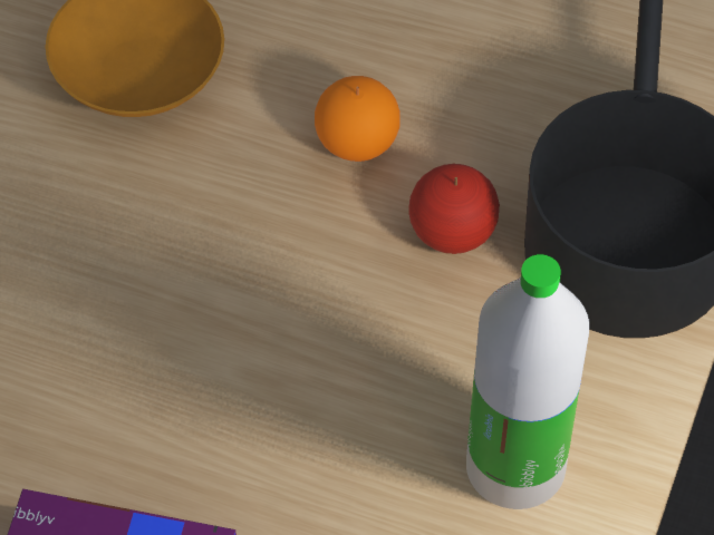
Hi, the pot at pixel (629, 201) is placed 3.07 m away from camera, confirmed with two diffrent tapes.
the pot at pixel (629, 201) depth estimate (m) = 3.07
